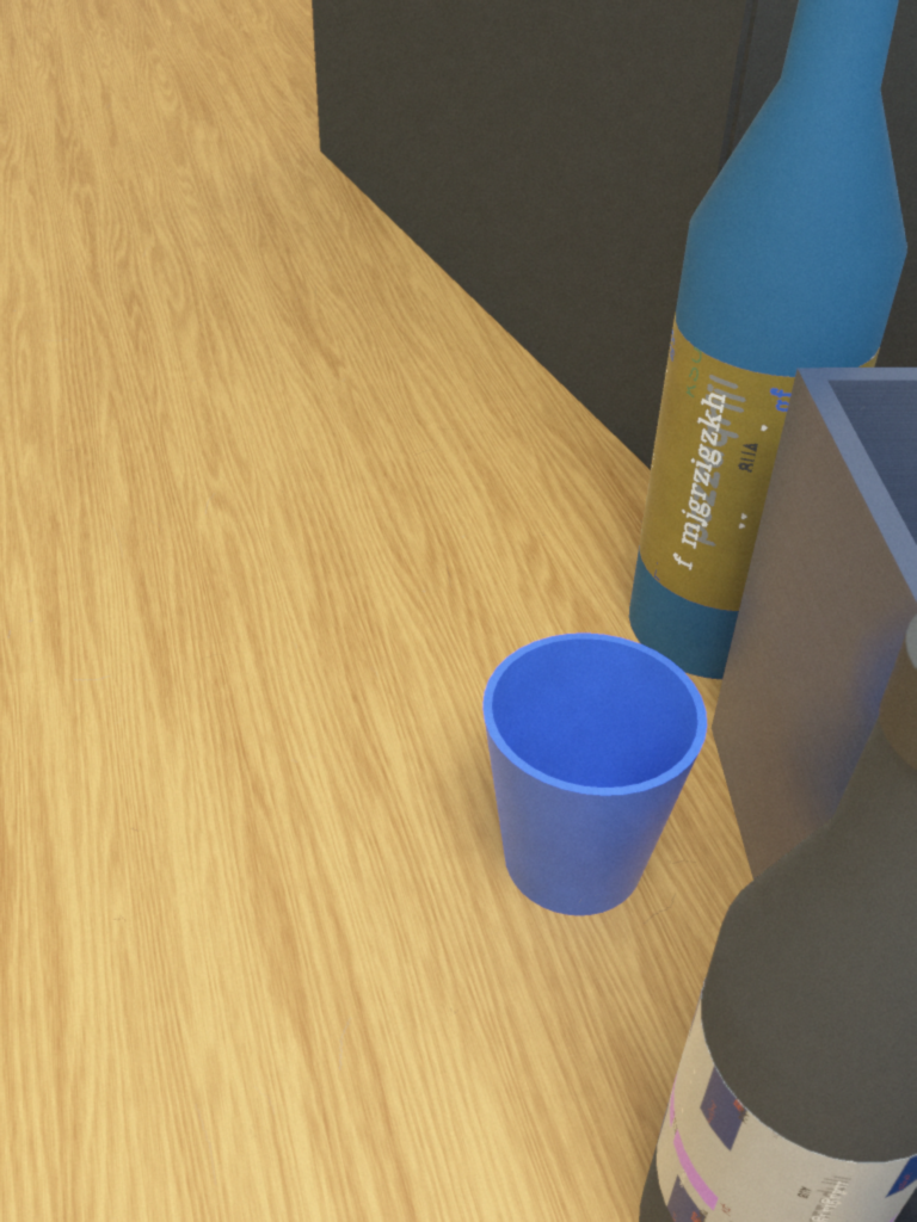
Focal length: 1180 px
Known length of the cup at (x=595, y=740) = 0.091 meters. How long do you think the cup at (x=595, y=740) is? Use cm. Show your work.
Real size: about 9.1 cm (as stated)
So the length is 9.1 cm.
